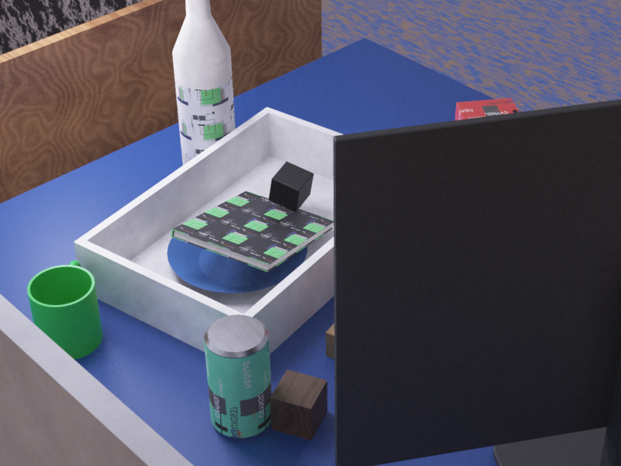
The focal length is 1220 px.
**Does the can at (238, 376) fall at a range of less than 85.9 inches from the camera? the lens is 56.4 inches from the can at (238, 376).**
yes

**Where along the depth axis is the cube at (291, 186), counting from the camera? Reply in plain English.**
70.7 inches from the camera.

